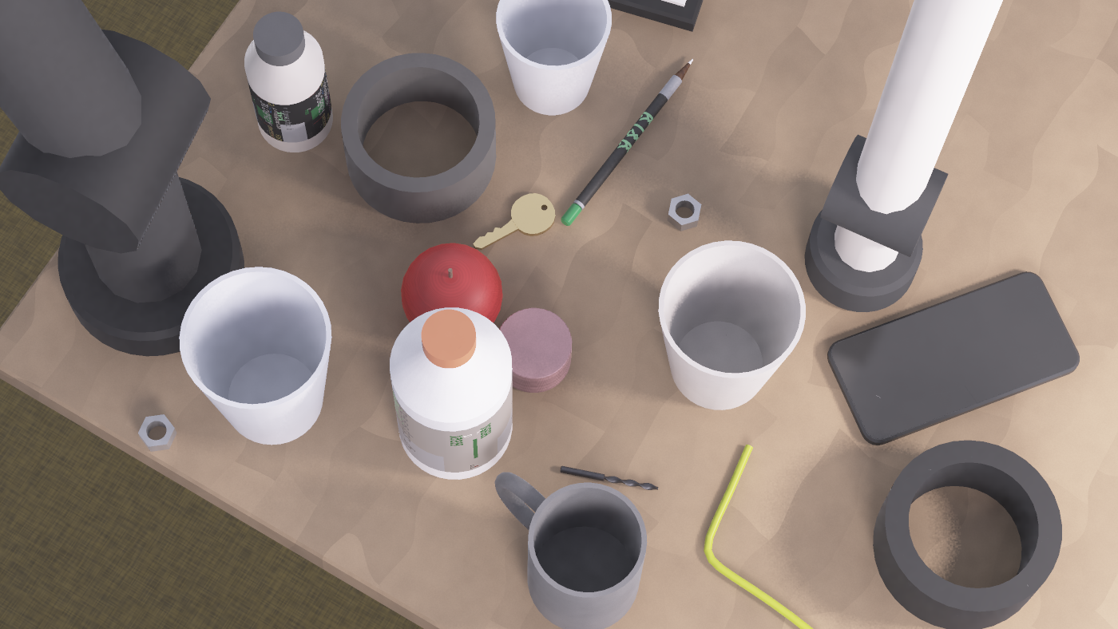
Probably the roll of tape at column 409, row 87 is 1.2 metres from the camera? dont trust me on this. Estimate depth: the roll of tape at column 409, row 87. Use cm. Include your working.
Physical size ≈ 9.4 cm
Edge pixels: (342, 138), (495, 138)
Size in the image = 495 - 342 = 153 px
Focal length ≈ 2300 px
Depth = focal length * physical size / size in the image = 2300 * 9.4 / 153 = 141.3 cm
